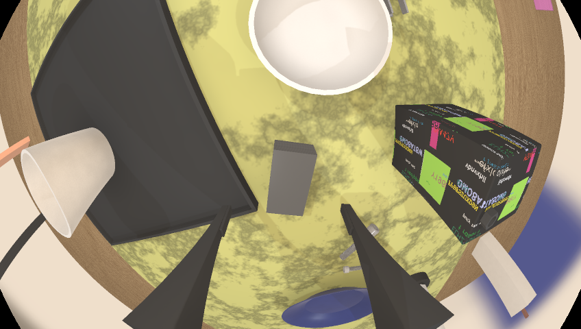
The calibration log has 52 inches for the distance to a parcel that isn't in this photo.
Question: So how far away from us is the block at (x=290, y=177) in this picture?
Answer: Approx. 5.3 inches.

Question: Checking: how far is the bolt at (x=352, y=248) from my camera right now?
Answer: Approx. 7.5 inches.

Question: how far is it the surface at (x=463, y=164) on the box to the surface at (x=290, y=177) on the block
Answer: Approx. 4.2 inches.

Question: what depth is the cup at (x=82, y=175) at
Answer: Approx. 3.6 inches.

